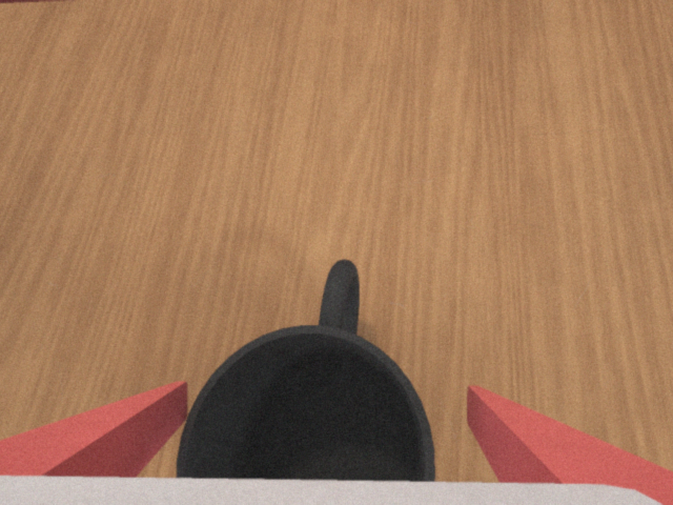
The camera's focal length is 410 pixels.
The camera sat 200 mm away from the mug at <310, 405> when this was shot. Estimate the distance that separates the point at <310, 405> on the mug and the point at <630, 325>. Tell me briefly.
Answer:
163 mm
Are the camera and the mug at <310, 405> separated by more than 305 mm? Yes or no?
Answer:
no
